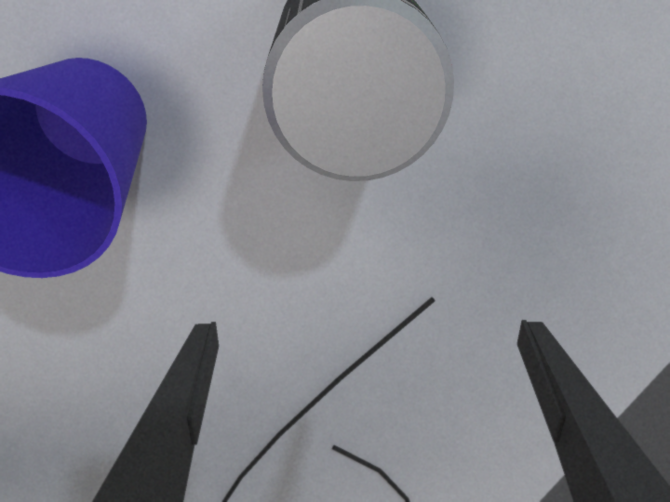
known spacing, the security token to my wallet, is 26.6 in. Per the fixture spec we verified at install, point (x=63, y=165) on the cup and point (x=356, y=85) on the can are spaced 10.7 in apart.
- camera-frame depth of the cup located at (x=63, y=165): 19.1 in
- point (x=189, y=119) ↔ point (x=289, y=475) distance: 16.1 in
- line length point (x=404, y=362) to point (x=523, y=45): 12.1 in
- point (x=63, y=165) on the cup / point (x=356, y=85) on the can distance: 10.7 in
